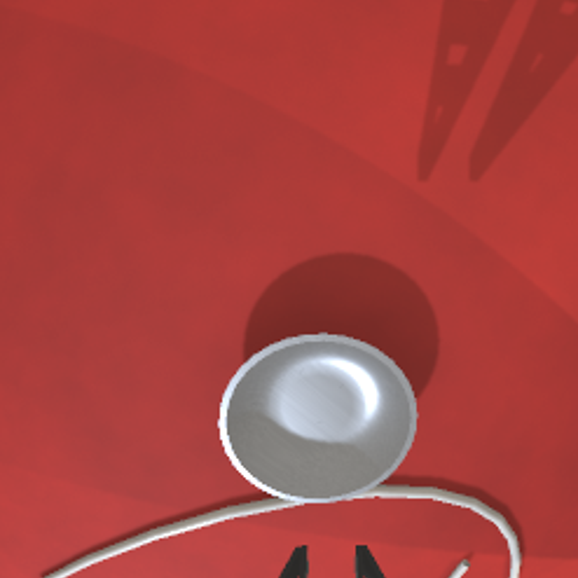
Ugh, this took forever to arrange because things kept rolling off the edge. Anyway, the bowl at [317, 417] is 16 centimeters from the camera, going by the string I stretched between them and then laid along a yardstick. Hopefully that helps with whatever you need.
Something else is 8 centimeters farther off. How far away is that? 24 centimeters.
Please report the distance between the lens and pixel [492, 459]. 16.8 centimeters.
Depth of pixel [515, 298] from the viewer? 15 centimeters.
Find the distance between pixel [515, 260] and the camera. 14.6 centimeters.
